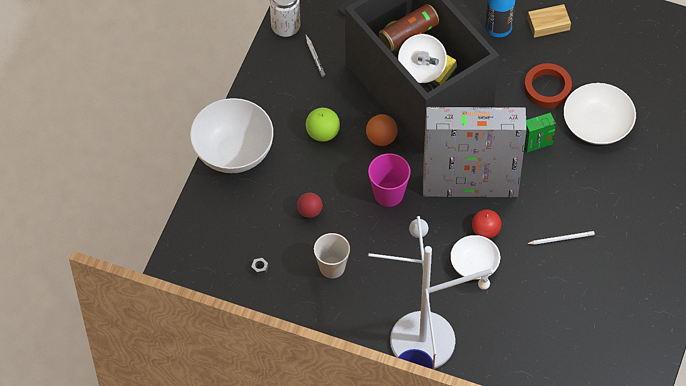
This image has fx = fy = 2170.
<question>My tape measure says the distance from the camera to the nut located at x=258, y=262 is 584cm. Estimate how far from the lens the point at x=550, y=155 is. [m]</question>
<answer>It's 6.02 meters away.</answer>
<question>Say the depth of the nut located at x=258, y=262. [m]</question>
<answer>That's 5.84 meters.</answer>
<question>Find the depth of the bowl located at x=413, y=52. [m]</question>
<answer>5.95 meters.</answer>
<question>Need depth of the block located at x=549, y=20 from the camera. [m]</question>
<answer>It's 6.2 meters away.</answer>
